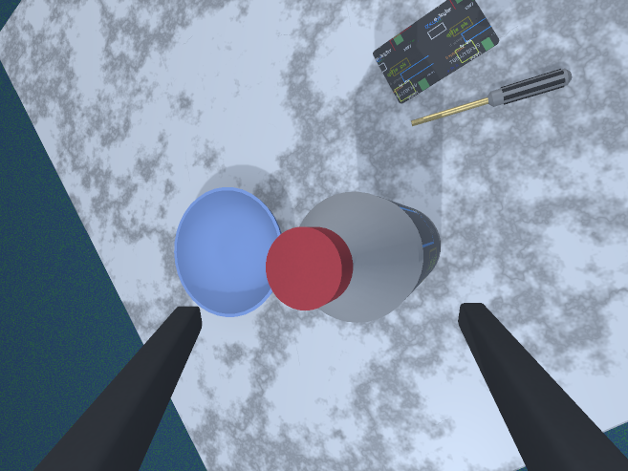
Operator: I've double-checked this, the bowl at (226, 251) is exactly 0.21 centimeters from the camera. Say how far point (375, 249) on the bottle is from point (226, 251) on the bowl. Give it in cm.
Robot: roughly 24.8 centimeters
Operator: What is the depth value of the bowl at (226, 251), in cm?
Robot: It looks closer to 37.8 centimeters, so I'd double-check that 0.21 centimeters.
